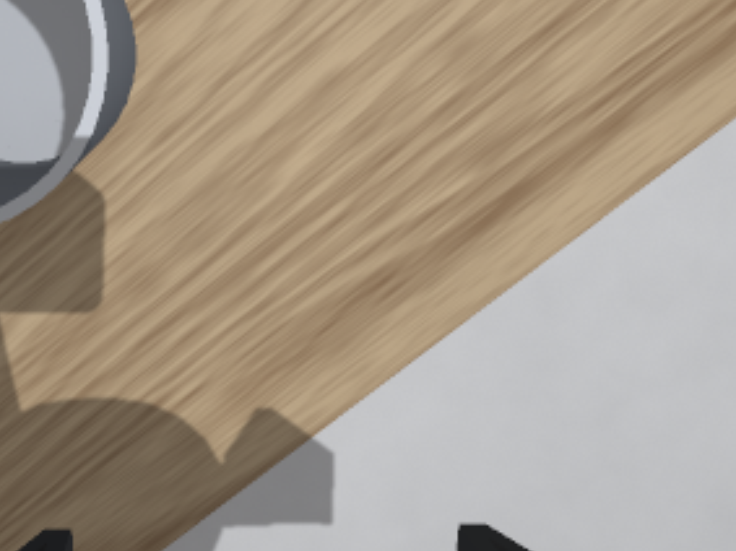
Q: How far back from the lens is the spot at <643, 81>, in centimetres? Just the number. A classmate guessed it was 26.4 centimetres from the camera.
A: 32.4
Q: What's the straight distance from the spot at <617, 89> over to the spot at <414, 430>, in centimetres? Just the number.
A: 13
